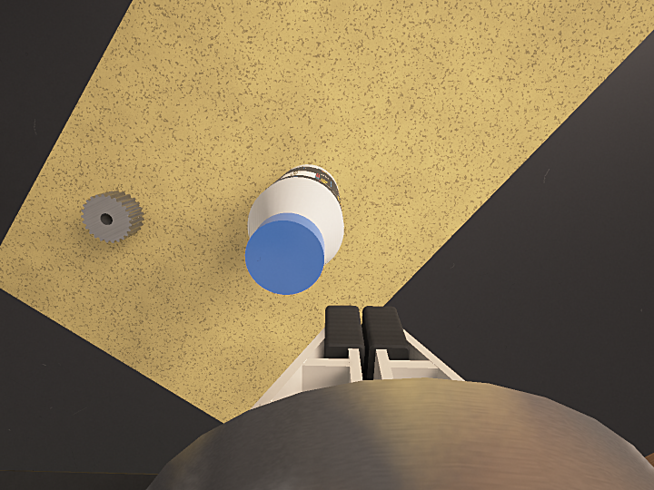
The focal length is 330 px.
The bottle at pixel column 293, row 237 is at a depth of 12.4 cm.
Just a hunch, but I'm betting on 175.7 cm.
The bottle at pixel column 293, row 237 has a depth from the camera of 12.4 cm.
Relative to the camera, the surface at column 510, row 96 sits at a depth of 23.7 cm.
